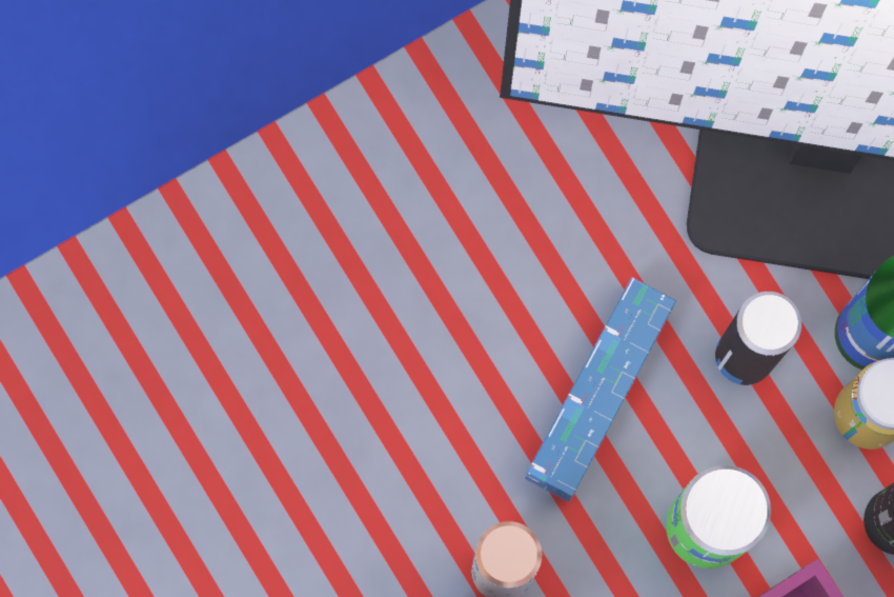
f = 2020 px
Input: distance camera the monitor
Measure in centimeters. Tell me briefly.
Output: Looks like 158 centimeters.
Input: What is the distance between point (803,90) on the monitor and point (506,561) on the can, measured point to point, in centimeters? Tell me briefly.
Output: 44 centimeters or so.
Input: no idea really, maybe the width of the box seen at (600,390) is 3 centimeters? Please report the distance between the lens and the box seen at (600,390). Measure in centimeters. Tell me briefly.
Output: Maybe 173 centimeters.
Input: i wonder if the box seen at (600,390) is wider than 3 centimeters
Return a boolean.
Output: True
